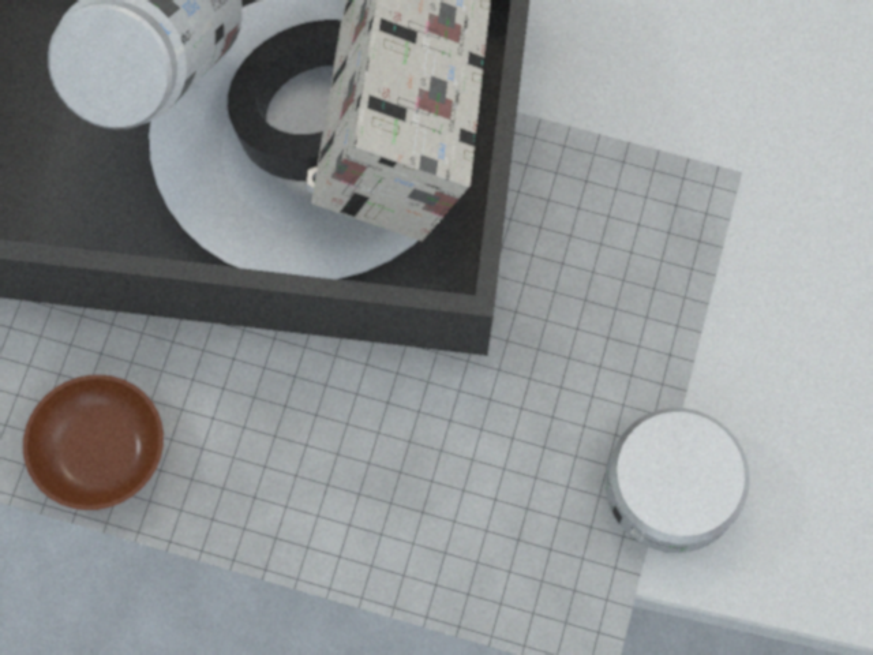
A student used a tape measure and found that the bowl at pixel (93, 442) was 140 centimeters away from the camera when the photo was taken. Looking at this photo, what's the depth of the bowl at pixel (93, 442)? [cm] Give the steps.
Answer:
Distance ≈ 140.0 cm (given)
There's nothing to calculate: the depth is 140.0 cm.
